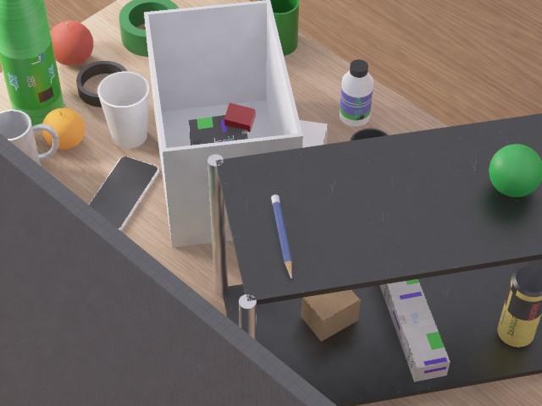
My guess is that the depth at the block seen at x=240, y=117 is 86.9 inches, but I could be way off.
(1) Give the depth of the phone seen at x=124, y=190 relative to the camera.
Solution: Roughly 71.5 inches.
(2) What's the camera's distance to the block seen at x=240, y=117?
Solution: Roughly 66.5 inches.
